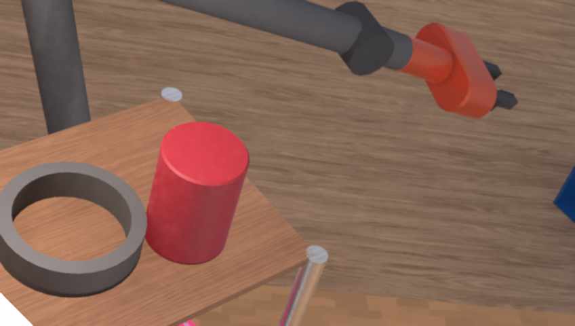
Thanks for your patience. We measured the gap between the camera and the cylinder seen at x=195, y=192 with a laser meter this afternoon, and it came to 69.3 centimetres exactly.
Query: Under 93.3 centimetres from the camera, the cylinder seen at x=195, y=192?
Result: Yep.
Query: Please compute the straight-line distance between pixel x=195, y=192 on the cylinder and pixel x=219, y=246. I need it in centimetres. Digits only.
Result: 6.4
